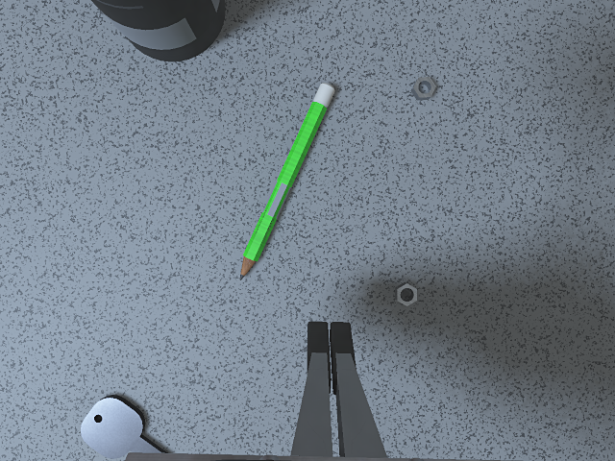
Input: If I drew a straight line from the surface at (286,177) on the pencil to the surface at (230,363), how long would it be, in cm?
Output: 9.5 centimeters.
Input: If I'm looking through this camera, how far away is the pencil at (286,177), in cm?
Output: 20.4 centimeters.
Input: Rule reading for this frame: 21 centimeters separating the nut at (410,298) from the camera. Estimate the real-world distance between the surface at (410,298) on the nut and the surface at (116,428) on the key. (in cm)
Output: 15.4 centimeters.
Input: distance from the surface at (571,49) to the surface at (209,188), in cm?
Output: 18.9 centimeters.
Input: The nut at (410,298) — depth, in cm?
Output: 21 centimeters.
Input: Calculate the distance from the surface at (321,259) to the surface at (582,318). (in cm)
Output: 13.3 centimeters.
